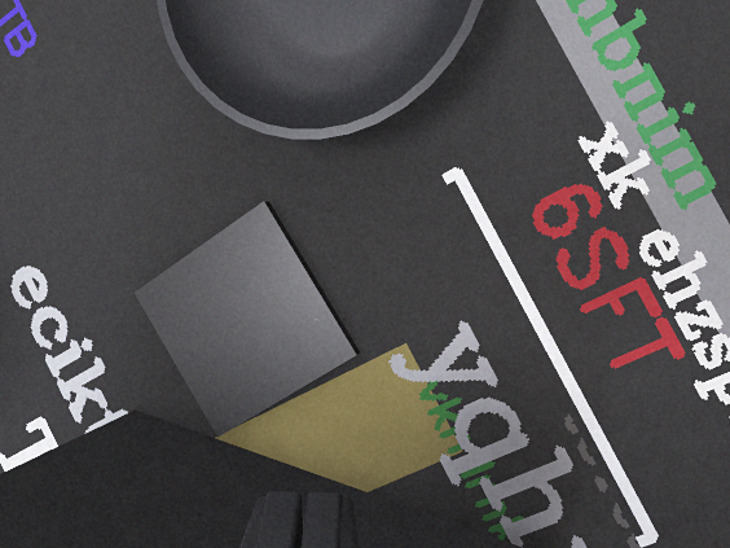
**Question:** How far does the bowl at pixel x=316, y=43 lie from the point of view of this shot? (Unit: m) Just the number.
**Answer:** 0.2

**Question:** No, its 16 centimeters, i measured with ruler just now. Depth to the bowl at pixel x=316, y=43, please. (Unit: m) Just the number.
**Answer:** 0.16

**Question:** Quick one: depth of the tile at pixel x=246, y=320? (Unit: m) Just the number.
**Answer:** 0.169

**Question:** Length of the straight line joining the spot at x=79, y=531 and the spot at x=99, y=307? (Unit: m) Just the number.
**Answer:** 0.081

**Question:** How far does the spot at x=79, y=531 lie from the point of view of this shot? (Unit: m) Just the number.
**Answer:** 0.12

